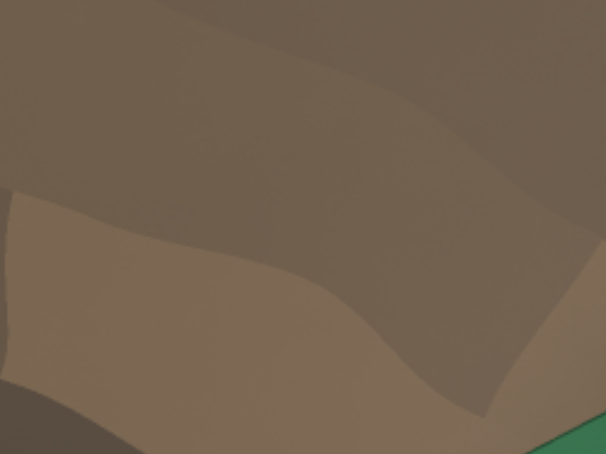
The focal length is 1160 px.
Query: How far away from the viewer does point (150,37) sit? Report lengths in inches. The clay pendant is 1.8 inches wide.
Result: 7.3
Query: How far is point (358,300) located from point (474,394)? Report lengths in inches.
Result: 1.1
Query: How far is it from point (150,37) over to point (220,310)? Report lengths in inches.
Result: 1.9
